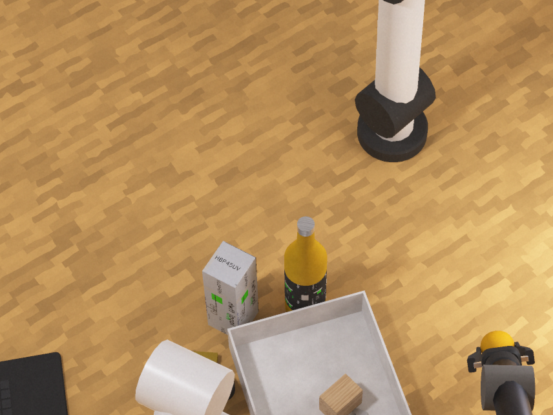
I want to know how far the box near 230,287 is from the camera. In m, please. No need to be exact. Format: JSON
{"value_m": 2.6}

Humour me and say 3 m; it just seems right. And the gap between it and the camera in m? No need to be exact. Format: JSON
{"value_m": 2.6}

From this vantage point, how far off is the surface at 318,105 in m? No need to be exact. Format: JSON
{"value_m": 3}

